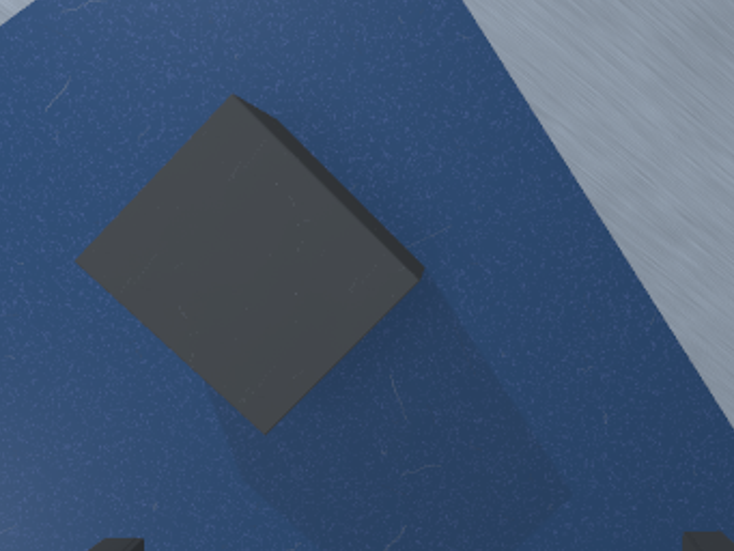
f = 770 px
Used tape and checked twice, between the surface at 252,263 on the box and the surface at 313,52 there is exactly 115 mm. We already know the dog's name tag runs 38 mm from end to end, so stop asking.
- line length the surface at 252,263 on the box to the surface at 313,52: 115 mm
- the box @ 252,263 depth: 285 mm
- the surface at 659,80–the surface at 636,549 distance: 222 mm
